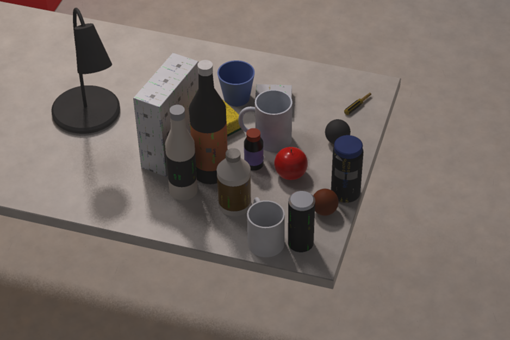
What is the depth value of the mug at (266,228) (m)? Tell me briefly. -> Approximately 2.34 m.
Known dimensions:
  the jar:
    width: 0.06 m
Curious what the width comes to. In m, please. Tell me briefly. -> 0.06 m, as you mentioned.
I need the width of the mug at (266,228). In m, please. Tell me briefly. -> 0.07 m
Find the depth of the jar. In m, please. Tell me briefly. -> 2.41 m.
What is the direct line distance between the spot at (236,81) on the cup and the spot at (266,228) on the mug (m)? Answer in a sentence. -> It comes to 0.52 m.
